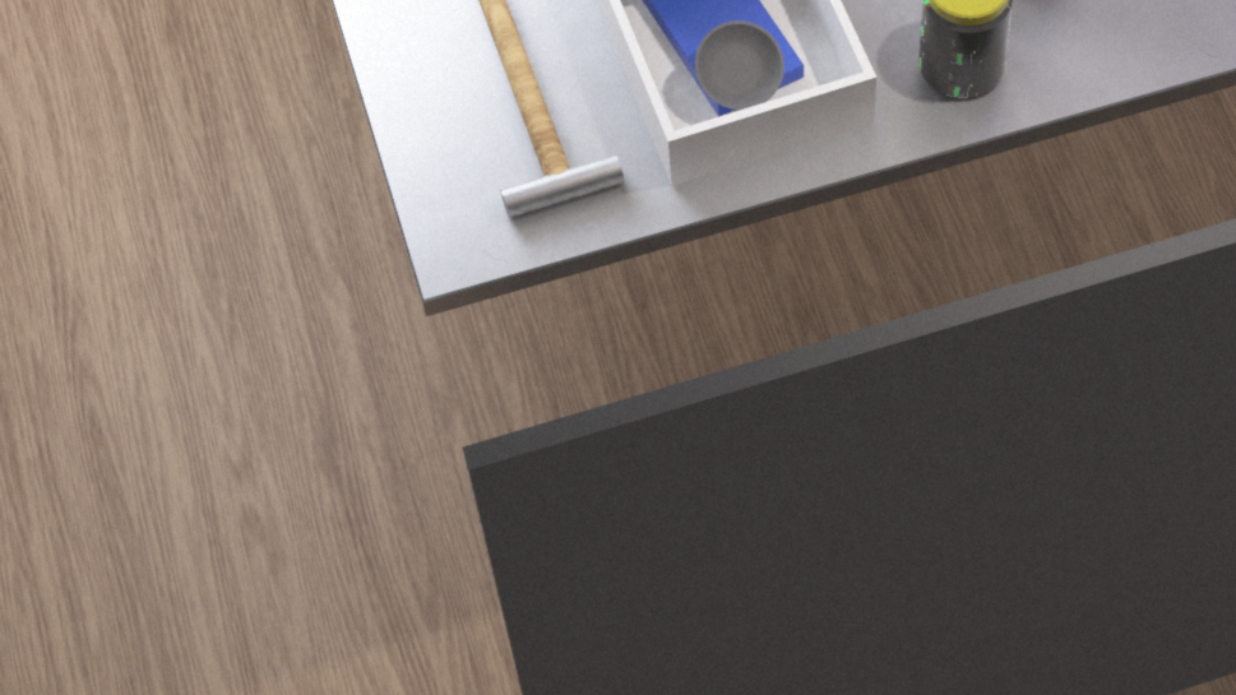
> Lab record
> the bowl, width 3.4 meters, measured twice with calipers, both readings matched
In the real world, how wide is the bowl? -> I think there's been a mix-up: it looks like 0.08 meters, not 3.4 meters.
